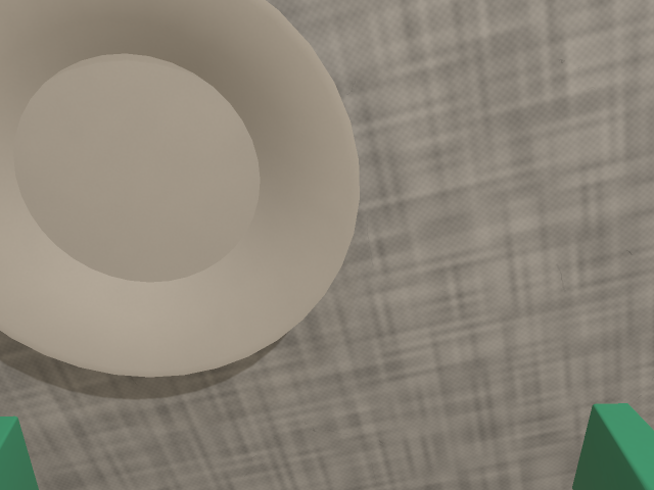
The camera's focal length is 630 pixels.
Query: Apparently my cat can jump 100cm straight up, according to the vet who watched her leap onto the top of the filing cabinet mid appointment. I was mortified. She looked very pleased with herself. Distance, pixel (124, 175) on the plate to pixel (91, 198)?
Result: 1.4cm
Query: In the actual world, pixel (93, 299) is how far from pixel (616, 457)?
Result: 17.4cm
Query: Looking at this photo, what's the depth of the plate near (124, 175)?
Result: 19.9cm
